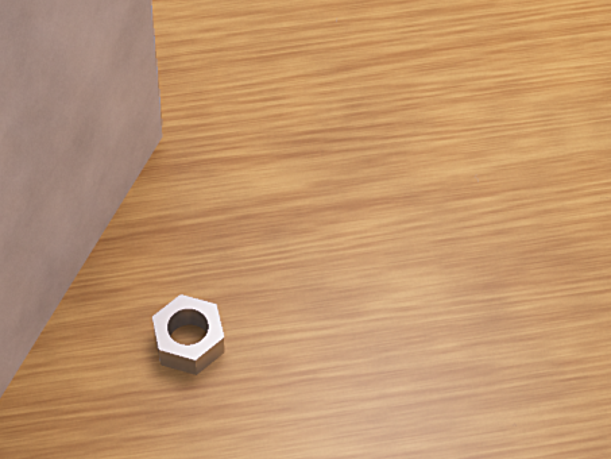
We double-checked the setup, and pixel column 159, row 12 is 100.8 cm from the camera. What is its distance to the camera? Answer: 100.8 cm, going by the figure you gave.
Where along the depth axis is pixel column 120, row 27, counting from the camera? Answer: That's 81.1 cm.
